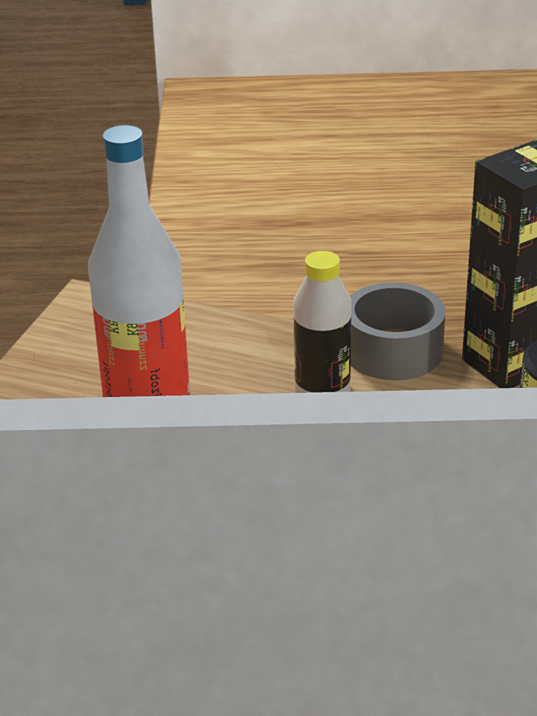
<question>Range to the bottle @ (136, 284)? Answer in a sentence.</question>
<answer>Seen from the camera, the bottle @ (136, 284) lies at a depth of 1127mm.</answer>
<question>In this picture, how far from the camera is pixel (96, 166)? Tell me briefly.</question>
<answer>The camera depth at pixel (96, 166) is 3616mm.</answer>
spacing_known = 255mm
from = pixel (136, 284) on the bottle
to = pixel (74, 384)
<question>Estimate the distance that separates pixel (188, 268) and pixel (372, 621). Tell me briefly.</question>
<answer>The straight-line distance between pixel (188, 268) and pixel (372, 621) is 987mm.</answer>
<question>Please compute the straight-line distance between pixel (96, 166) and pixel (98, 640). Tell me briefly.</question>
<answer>The 3D distance between pixel (96, 166) and pixel (98, 640) comes to 3297mm.</answer>
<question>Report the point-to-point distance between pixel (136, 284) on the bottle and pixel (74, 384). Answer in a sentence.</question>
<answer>Taking depth into account, pixel (136, 284) on the bottle and pixel (74, 384) are 255mm apart.</answer>
